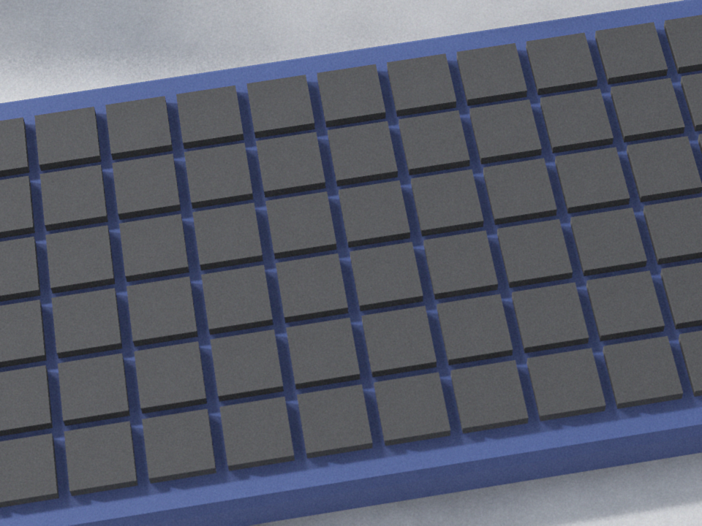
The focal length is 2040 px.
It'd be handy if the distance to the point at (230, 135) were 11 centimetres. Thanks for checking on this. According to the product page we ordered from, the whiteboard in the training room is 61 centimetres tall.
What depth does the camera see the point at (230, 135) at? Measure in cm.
54

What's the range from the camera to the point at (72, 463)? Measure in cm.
49

